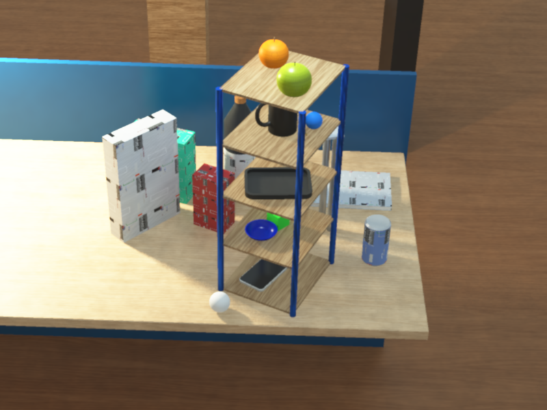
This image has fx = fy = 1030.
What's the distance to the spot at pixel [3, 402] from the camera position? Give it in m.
Approx. 3.29 metres.
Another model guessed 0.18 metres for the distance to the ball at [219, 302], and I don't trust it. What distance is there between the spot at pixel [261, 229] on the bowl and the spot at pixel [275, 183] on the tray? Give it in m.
Approx. 0.14 metres.
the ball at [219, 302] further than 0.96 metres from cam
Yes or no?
Yes.
